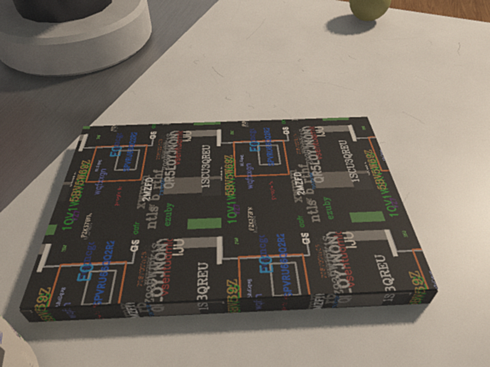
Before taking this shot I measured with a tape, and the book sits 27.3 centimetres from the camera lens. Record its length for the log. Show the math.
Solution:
Distance from the camera = 27.3 cm (your figure)
Edges: (48, 224), (404, 208)
Apparent size = √((404 - 48)² + (224 - 208)²) = 356 px
Focal length ≈ 410 px
Actual size = distance from the camera × apparent size / focal length = 27.3 × 356 / 410 = 23.7 cm
